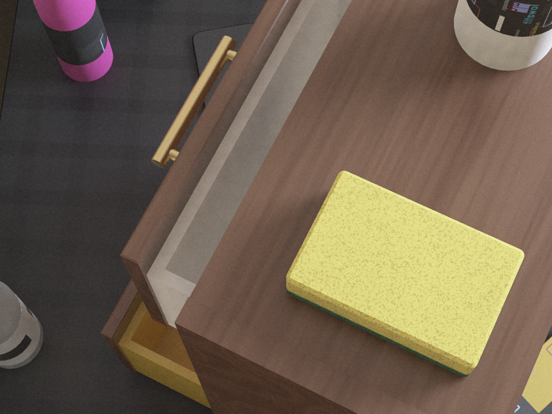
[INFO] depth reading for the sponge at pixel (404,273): 55.2 cm
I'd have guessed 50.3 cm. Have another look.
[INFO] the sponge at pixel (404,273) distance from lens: 55.2 cm
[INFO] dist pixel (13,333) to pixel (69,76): 33.2 cm
